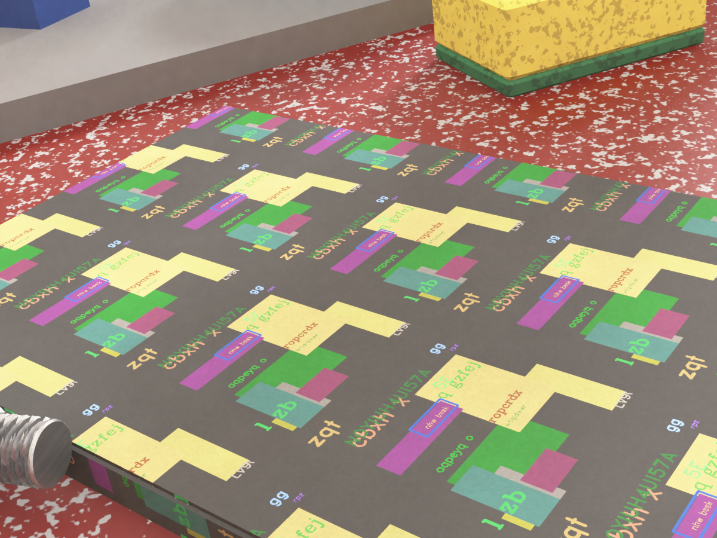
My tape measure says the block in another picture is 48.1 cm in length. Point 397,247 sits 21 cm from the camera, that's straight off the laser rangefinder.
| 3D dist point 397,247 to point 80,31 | 20.2 cm |
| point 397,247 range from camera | 21 cm |
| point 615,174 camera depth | 24.6 cm |
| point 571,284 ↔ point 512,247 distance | 1.8 cm |
